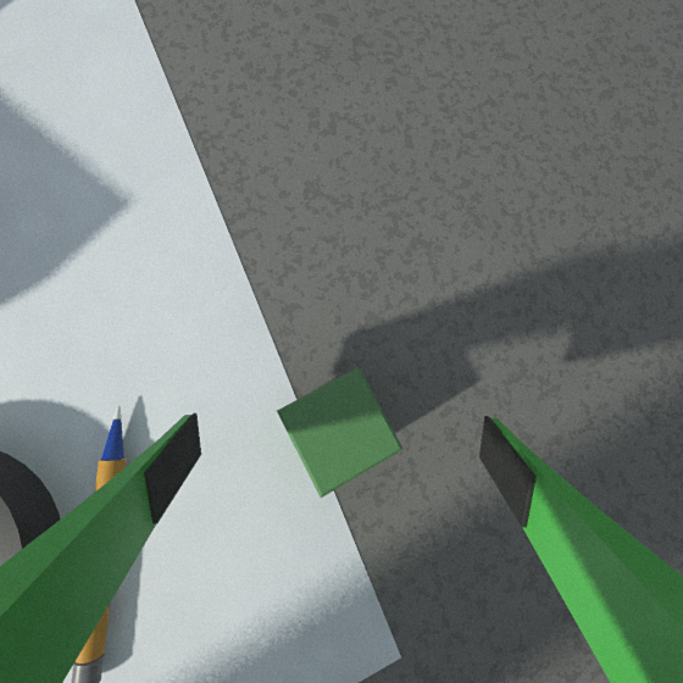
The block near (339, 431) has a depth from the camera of 14.6 cm.
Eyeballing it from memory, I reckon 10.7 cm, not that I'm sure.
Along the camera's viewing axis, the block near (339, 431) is 14.6 cm out.
